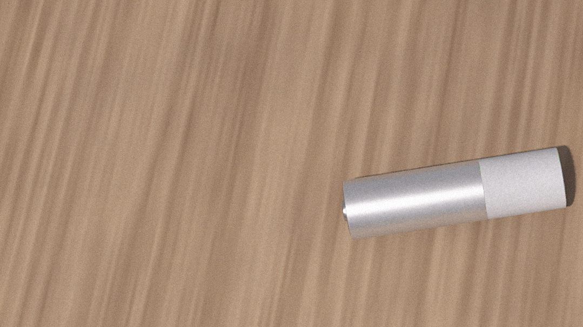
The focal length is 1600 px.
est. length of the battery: 0.066 m.
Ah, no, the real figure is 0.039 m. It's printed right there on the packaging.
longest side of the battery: 0.039 m.
